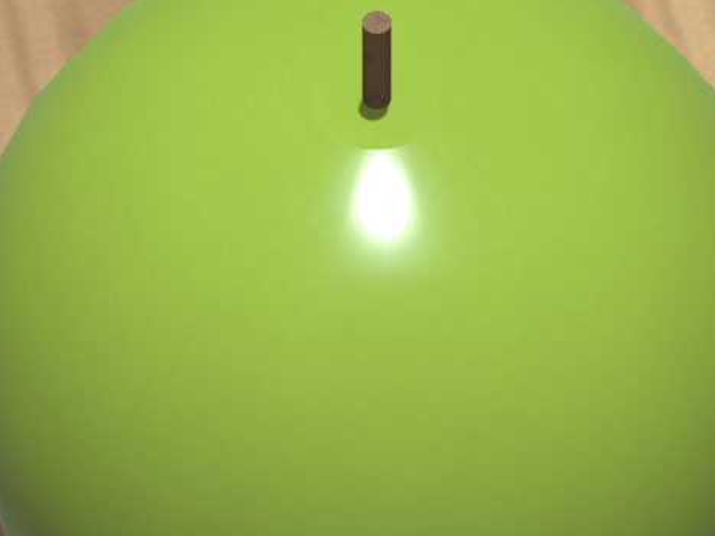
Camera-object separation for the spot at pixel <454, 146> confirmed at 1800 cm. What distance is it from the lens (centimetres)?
About 29 cm, going by the photo. Is 1800 cm a typo?
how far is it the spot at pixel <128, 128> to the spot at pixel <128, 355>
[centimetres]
About 2.1 cm
